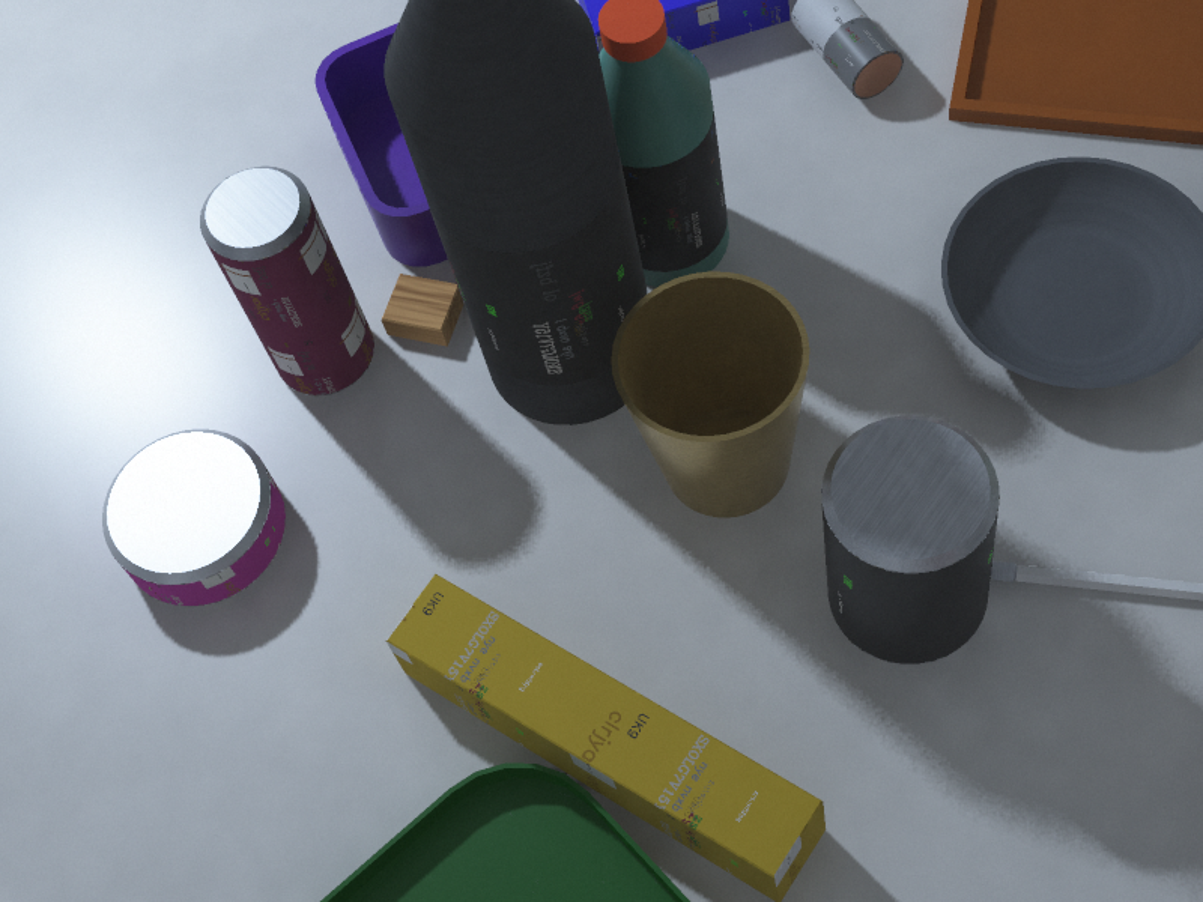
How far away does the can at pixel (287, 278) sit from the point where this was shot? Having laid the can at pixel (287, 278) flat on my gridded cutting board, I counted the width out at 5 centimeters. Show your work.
Actual span = 5.0 cm (as stated)
Edges: (240, 305), (337, 257)
Apparent span = sqrt((337 - 240)^2 + (305 - 257)^2) = 108 px
Focal length: about 1900 px
Depth = focal length * actual span / apparent span = 1900 * 5.0 / 108 = 88.0 cm
